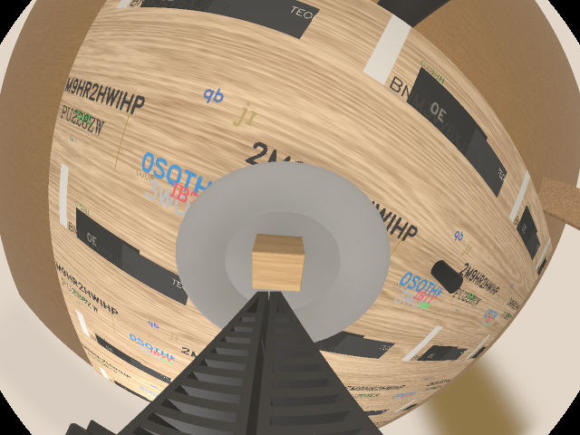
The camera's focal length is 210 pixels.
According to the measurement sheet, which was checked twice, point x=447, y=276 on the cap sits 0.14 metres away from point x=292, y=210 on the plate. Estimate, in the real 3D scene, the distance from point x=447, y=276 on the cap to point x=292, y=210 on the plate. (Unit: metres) 0.14
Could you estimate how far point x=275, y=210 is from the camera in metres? 0.13
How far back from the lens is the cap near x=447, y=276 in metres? 0.14
